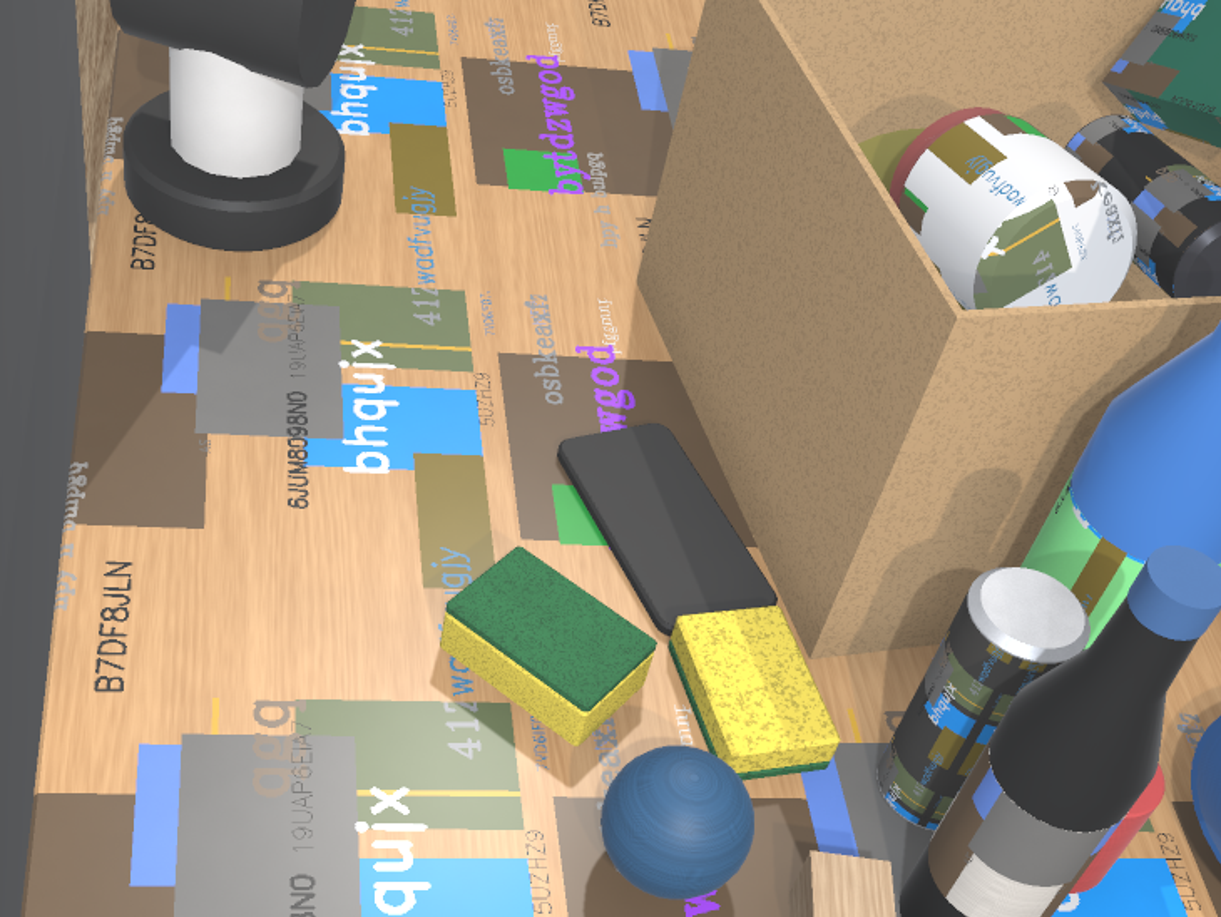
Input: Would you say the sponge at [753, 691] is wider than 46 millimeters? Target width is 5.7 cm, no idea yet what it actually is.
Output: yes
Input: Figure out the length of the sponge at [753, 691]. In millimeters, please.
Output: approx. 88 millimeters
